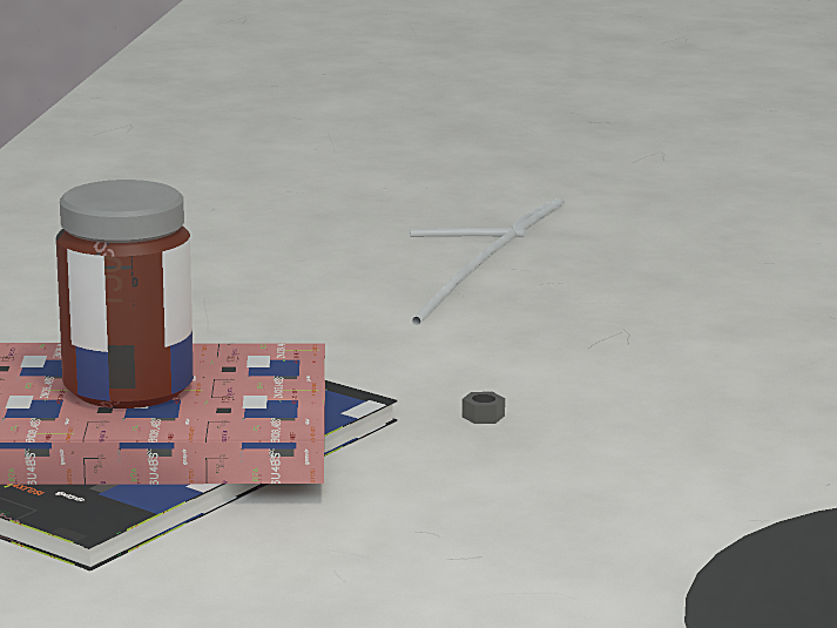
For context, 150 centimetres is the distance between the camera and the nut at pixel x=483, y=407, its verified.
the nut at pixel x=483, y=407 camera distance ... 150 centimetres
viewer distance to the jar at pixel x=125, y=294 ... 137 centimetres
